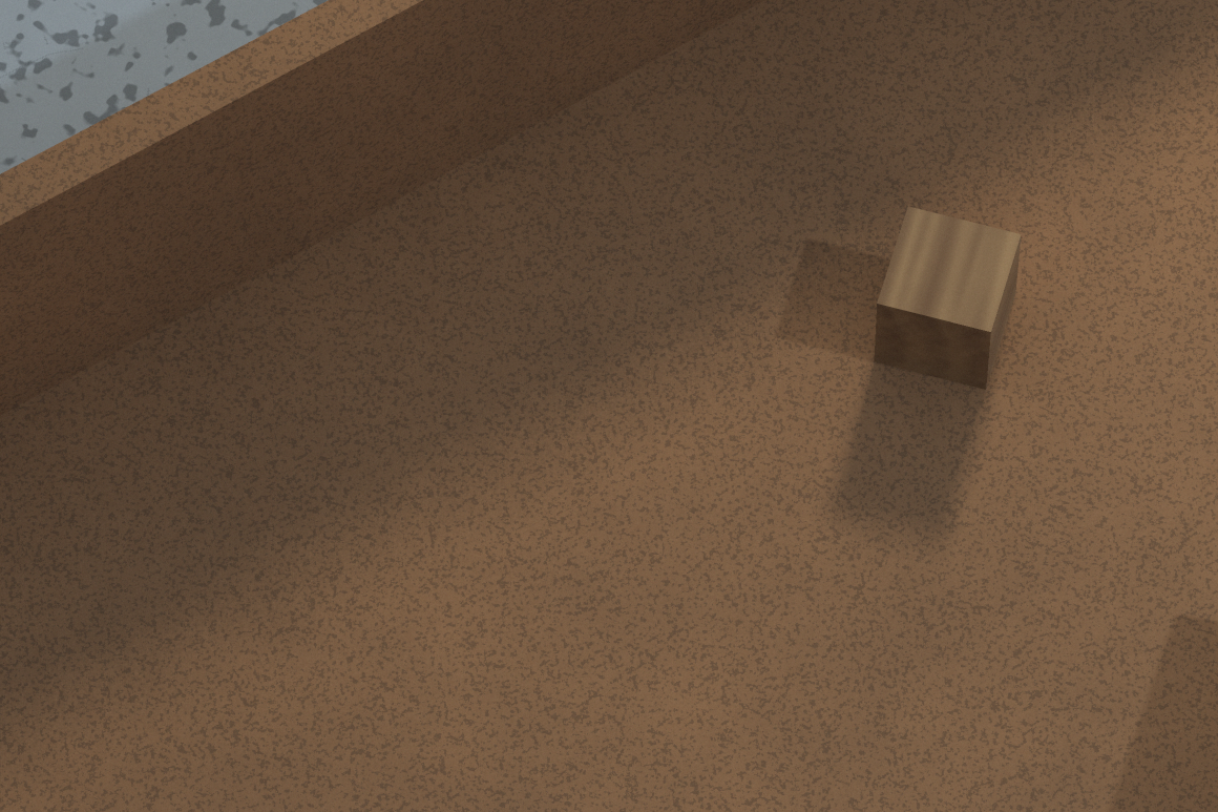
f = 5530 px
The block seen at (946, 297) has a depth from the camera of 118.8 cm.
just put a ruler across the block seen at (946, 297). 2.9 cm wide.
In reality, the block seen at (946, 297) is 2.9 cm wide.
